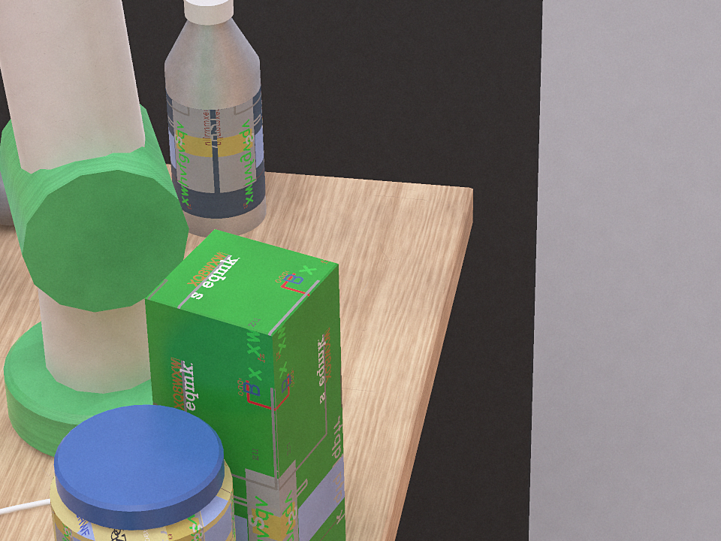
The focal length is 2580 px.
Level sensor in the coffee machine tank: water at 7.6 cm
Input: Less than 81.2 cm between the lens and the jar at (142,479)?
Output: No.
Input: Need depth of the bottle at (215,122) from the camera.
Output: 159.1 cm.
